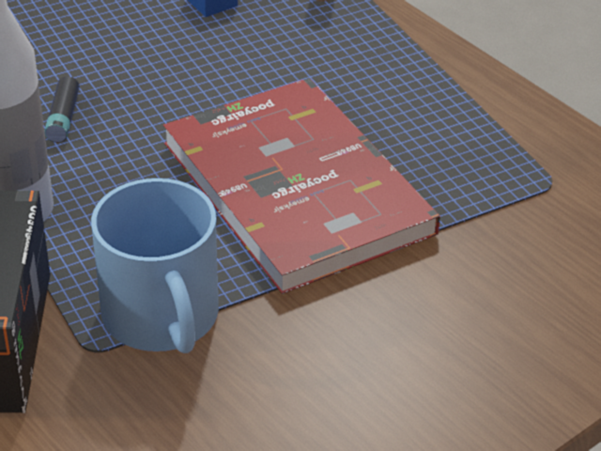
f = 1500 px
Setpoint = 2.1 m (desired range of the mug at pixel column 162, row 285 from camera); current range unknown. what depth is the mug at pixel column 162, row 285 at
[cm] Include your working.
Physical size ≈ 8.0 cm
Edges: (96, 268), (216, 264)
Size in pixels = √((216 − 96)² + (268 − 264)²) = 120 px
Distance = focal length × physical size / size in pixels = 1500 × 8.0 / 120 = 100.0 cm
